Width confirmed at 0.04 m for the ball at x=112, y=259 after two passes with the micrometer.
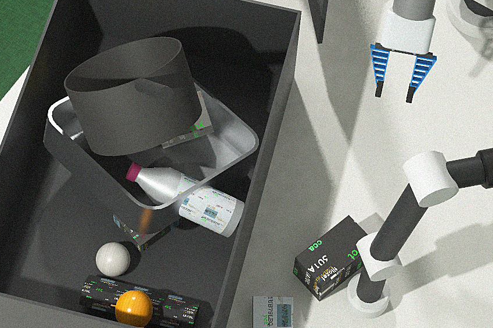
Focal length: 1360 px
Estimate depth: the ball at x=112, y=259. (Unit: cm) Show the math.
True size ≈ 4.0 cm (as stated)
Edges: (96, 259), (130, 259)
Size in the image = 130 - 96 = 34 px
Depth = focal length × true size / size in the image = 1360 × 4.0 / 34 = 160.0 cm
